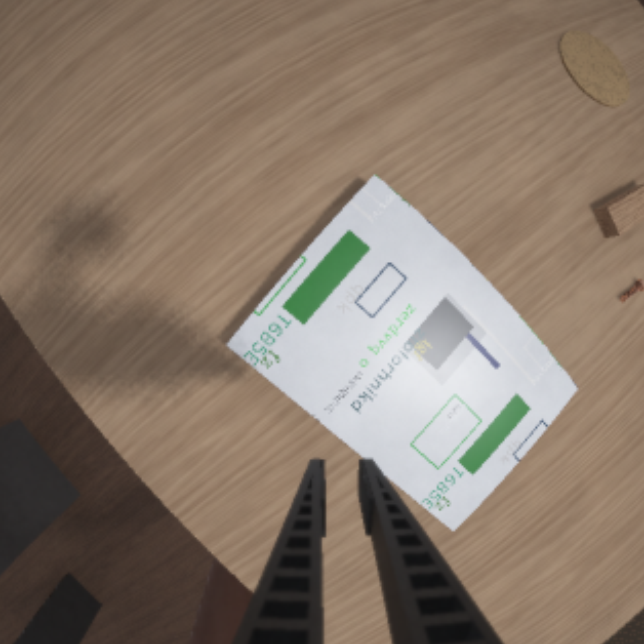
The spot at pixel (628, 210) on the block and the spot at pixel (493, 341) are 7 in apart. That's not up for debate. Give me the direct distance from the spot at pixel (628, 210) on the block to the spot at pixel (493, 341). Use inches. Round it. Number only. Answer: 7
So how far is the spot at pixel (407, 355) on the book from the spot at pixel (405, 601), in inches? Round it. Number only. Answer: 8
